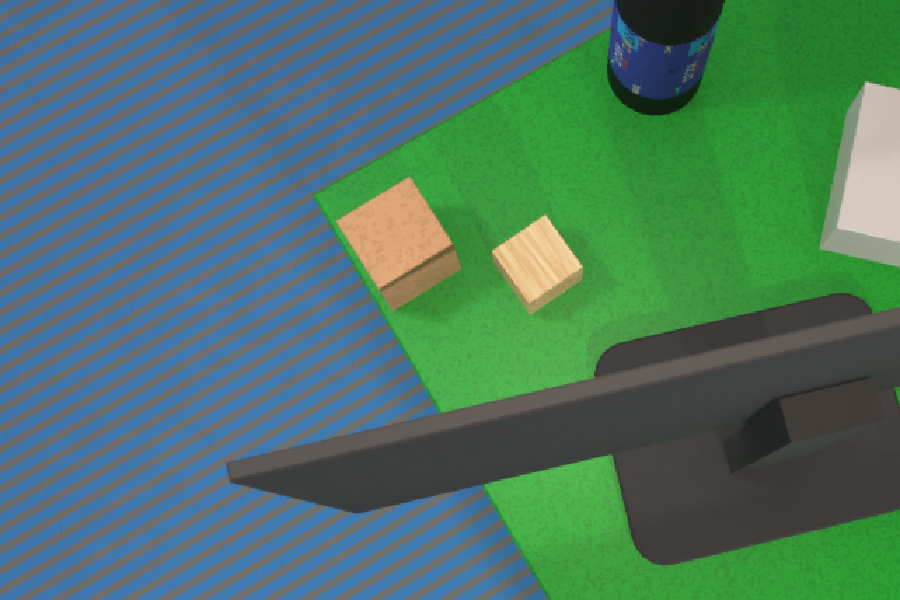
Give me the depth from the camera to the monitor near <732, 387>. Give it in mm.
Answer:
Around 653 mm.
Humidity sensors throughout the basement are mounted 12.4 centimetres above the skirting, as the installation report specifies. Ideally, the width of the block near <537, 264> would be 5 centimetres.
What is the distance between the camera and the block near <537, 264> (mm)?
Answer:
Around 1015 mm.
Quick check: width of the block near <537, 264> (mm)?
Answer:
Around 51 mm.
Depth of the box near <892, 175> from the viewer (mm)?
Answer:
Around 1013 mm.
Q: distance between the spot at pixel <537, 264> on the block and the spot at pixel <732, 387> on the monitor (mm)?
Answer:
Around 384 mm.
